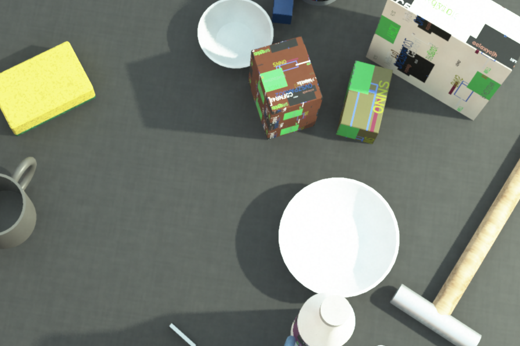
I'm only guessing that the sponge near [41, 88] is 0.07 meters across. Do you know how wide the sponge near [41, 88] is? Roughly 0.08 meters
